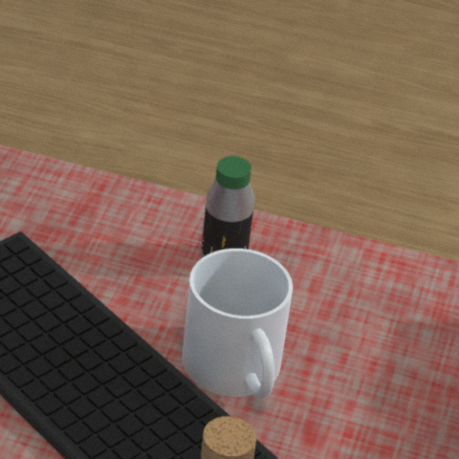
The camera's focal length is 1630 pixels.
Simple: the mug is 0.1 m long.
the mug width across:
0.07 m
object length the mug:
0.1 m
